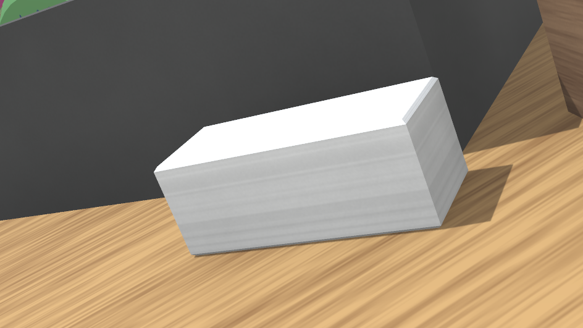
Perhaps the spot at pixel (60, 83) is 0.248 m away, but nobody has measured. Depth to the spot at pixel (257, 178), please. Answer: I'd estimate 0.205 m.
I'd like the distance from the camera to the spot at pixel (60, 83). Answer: About 0.283 m from the camera.
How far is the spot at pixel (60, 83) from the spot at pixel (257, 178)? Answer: Close to 0.112 m.
